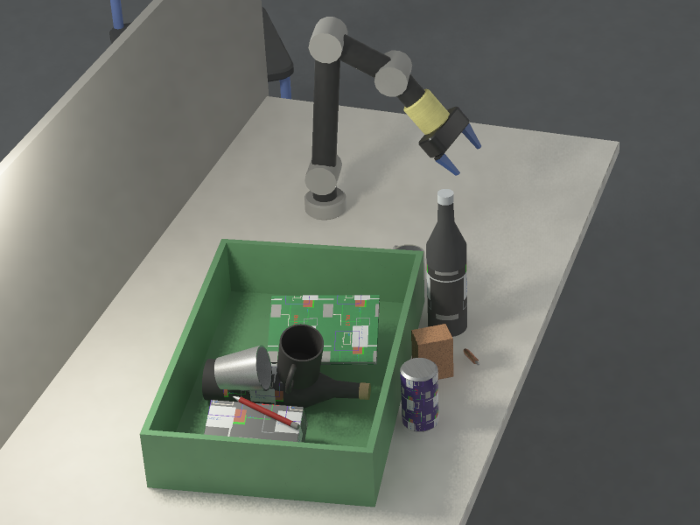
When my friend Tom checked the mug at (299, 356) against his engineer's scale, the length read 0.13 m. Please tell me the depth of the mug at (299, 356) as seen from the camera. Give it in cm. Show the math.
True size = 13.0 cm, as given
Opposite edges: (296, 389), (303, 323)
Size in pixels = √((303 − 296)² + (389 − 323)²) = 66 px
Focal length ≈ 1790 px
Distance from the camera = focal length × true size ÷ size in pixels = 1790 × 13.0 ÷ 66 = 352.6 cm
